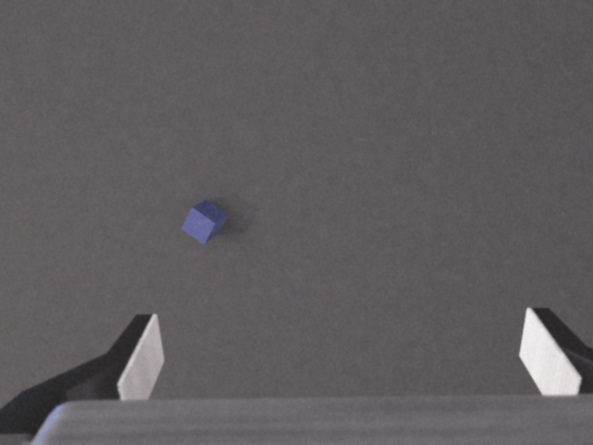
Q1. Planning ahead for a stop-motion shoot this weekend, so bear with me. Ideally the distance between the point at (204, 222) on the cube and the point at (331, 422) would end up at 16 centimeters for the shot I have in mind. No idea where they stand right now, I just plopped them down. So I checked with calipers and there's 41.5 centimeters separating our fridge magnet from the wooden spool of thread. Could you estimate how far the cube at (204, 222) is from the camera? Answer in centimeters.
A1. 31.9 centimeters

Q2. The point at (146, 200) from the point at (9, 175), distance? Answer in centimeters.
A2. 11.7 centimeters

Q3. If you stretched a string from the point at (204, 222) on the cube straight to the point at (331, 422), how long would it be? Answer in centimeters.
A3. 25.2 centimeters

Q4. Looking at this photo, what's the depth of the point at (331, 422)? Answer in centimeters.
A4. 7.7 centimeters

